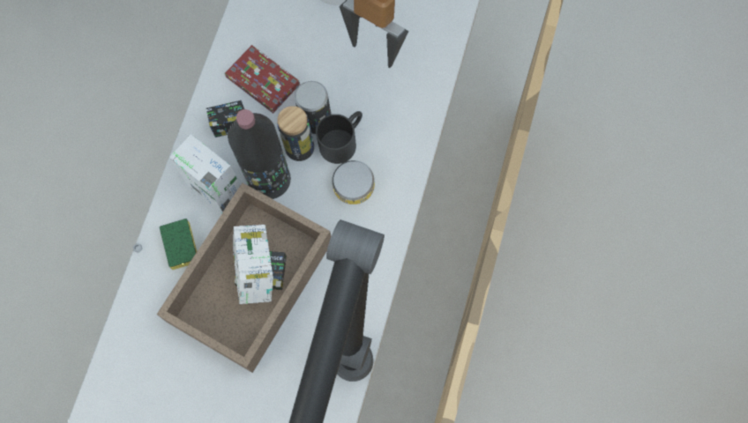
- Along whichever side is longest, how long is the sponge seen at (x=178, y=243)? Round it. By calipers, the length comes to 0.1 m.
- 0.1 m.
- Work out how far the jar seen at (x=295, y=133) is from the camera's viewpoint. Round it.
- About 1.9 m.
